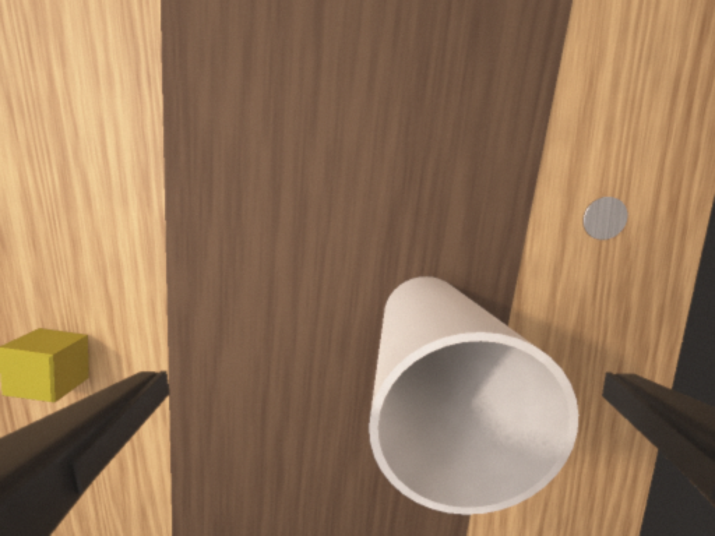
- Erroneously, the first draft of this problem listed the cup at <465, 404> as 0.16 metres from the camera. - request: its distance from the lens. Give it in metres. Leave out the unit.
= 0.189
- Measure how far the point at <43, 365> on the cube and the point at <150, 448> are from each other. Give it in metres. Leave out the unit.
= 0.093
